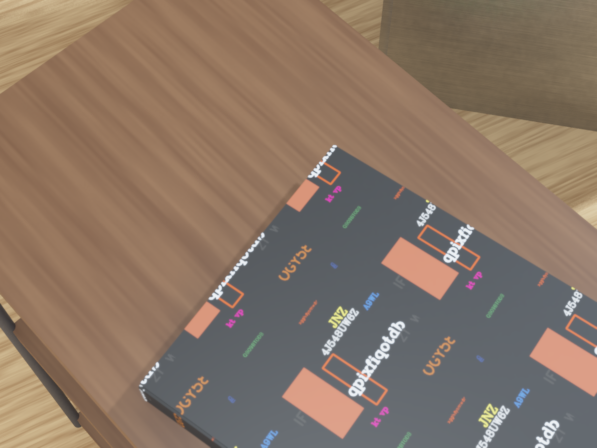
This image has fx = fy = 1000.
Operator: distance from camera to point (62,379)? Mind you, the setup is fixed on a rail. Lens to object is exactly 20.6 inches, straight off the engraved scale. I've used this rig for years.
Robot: 20.6 inches
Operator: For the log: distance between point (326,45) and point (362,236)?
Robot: approximately 3.8 inches
